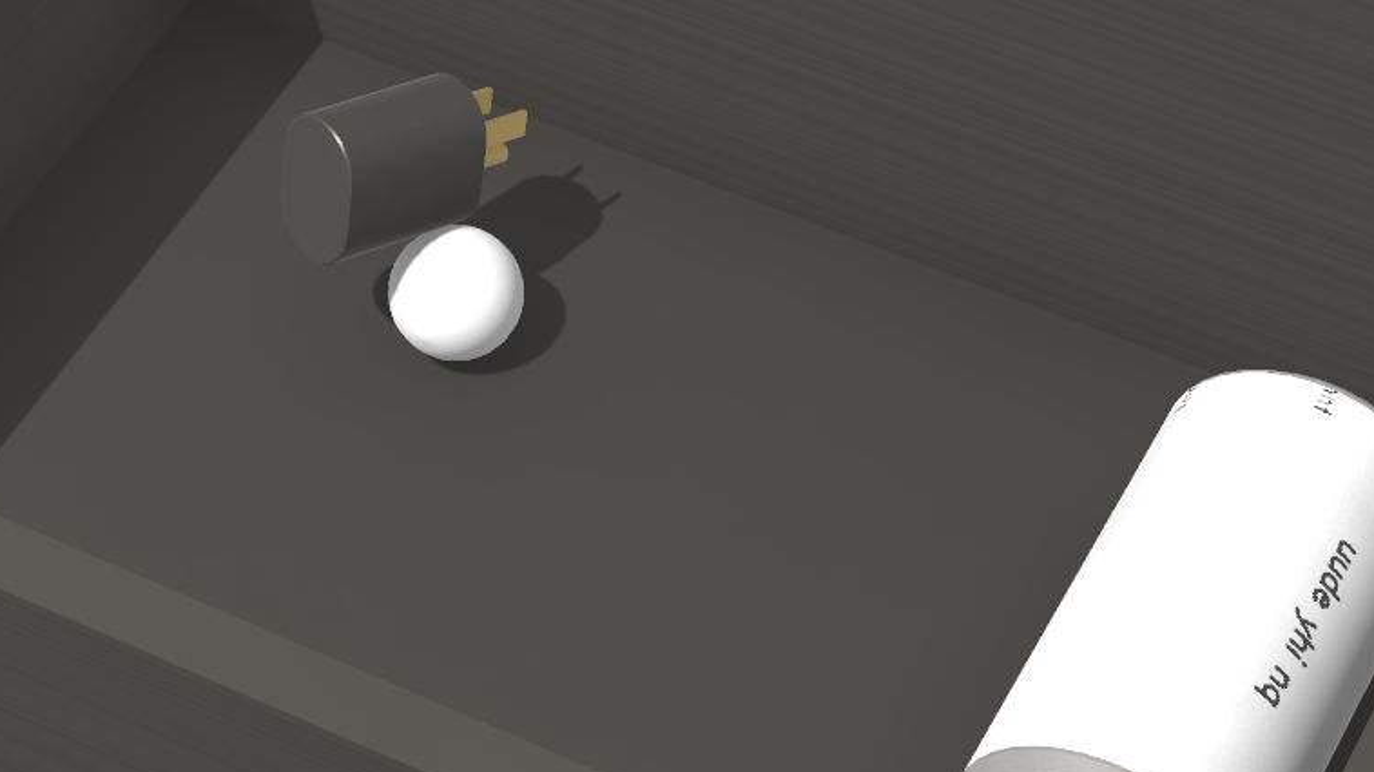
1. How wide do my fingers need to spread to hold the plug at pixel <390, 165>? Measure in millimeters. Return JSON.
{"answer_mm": 34}
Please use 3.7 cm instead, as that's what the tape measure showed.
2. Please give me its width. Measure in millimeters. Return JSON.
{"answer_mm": 37}
